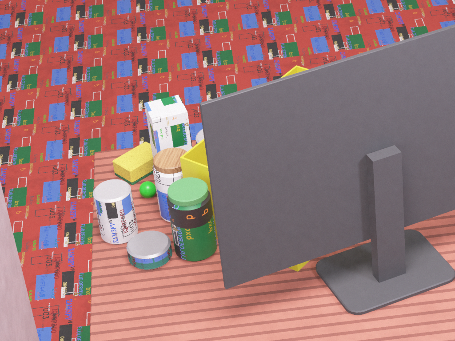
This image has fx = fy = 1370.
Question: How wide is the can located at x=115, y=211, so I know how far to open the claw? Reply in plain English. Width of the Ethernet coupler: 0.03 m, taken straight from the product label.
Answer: Measured across, the can located at x=115, y=211 comes to 0.07 m.

